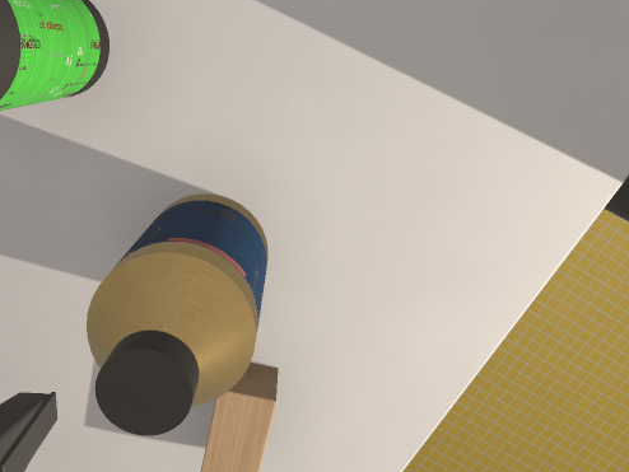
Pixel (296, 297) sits 33.1 cm from the camera.
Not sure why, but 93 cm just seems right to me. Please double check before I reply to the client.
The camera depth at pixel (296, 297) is 33.1 cm.
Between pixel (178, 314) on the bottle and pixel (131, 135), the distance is 13.2 cm.
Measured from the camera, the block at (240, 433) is 31.3 cm away.
